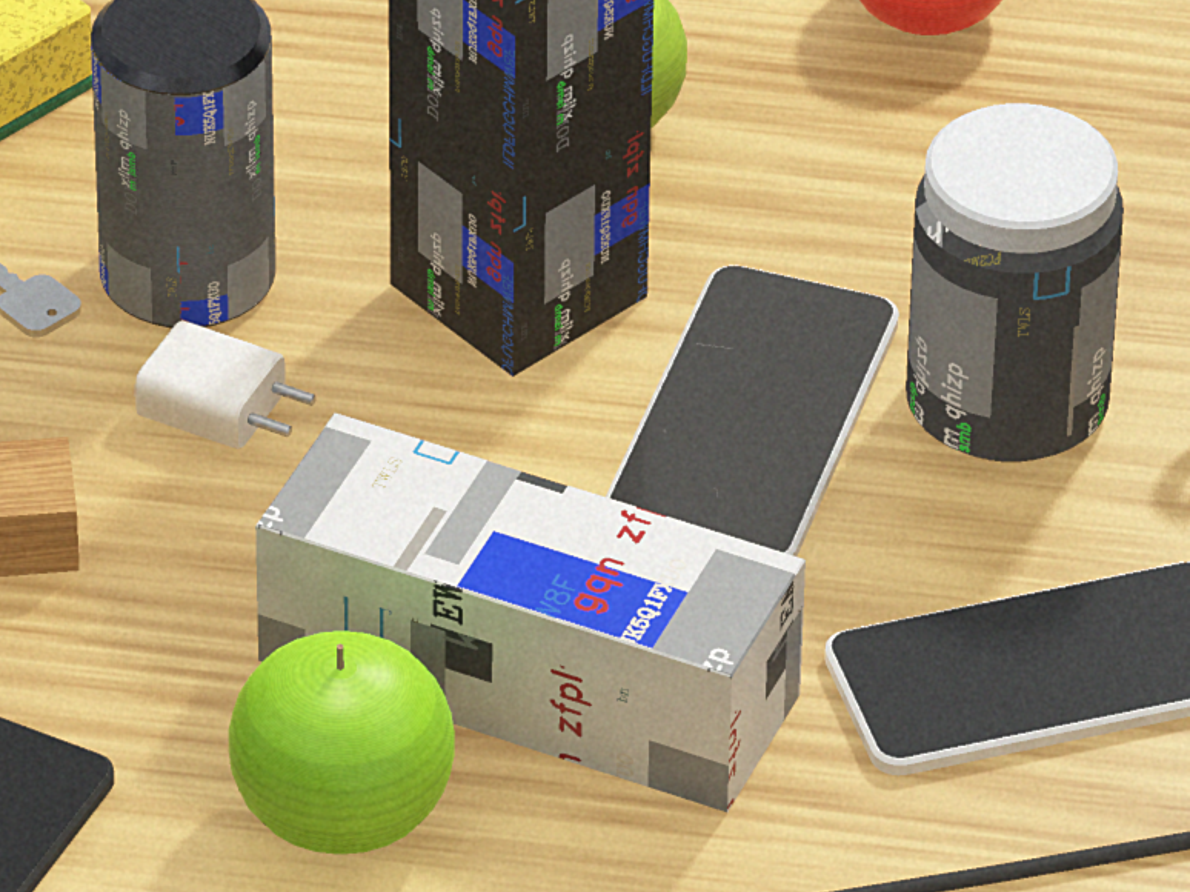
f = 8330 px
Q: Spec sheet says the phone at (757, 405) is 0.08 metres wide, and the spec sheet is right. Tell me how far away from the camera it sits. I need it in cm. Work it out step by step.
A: Actual size = 8.0 cm (given)
Opposite edges: (667, 363), (846, 442)
Size in pixels = √((846 - 667)² + (442 - 363)²) = 196 px
Depth = focal length · actual size / size in pixels = 8330 · 8.0 / 196 = 340.0 cm
